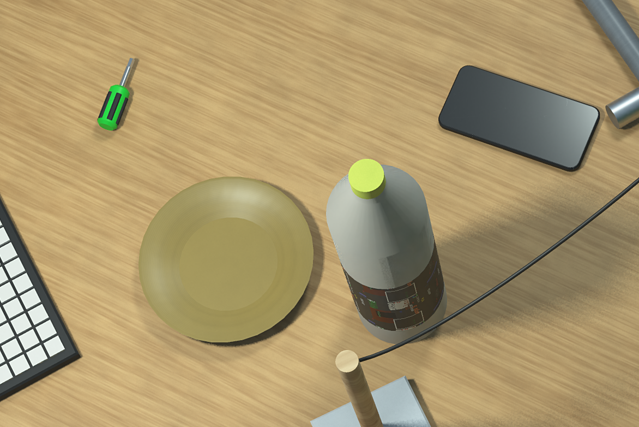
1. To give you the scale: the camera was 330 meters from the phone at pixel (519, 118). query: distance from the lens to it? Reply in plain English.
Roughly 2.07 meters. The 330 meters figure must have the wrong number or unit.
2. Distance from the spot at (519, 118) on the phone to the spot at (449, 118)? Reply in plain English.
0.07 meters
